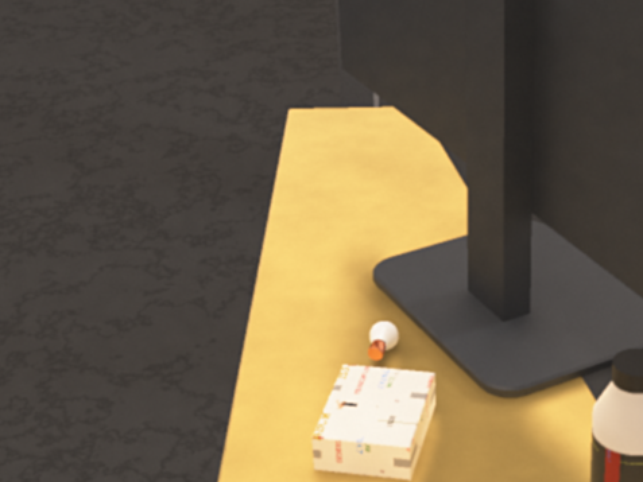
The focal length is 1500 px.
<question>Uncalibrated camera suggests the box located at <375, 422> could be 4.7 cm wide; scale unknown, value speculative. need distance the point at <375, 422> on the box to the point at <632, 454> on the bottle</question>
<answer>19.7 cm</answer>
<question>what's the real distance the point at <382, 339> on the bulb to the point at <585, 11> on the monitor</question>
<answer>30.4 cm</answer>
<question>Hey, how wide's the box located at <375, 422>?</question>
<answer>7.3 cm</answer>
